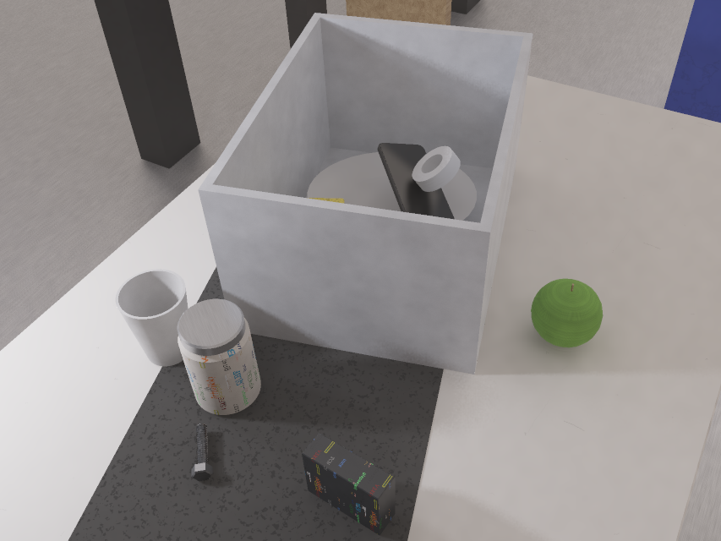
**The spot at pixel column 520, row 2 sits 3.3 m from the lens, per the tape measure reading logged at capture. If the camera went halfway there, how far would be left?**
1.65 m

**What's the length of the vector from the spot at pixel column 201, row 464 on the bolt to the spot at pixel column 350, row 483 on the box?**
0.171 m

